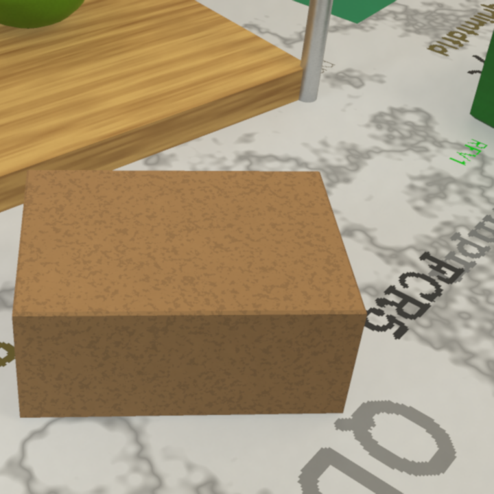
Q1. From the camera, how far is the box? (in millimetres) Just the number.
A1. 254

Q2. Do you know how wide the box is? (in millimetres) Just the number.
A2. 95

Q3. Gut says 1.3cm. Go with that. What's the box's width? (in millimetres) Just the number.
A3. 95

